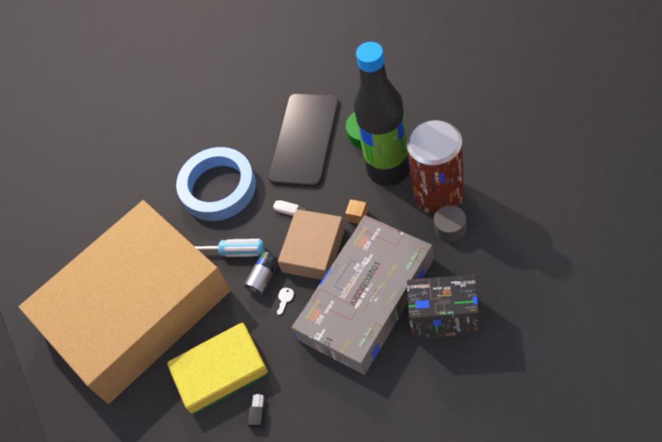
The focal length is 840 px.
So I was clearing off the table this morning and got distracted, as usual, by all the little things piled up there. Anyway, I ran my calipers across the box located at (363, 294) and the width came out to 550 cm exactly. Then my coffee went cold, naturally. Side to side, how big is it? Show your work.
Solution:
550 cm can't be right, so I'll go by the picture.
Distance ≈ 102.4 cm
Endpoints: (328, 270), (401, 313)
Size in pixels = √((401 - 328)² + (313 - 270)²) = 85 px
Actual size = distance × size in pixels / focal length = 102.4 × 85 / 840 = 10.4 cm
